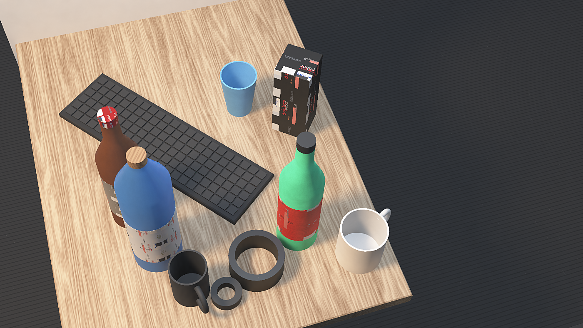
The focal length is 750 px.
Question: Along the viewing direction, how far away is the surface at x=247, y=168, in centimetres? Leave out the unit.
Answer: 144.7

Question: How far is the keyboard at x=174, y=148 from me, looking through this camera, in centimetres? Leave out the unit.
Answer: 146.9

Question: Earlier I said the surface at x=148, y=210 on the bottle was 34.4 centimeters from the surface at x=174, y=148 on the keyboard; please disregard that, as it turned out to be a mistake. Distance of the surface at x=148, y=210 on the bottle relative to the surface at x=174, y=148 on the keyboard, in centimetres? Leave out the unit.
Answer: 33

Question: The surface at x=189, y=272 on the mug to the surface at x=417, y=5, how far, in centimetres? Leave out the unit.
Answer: 195

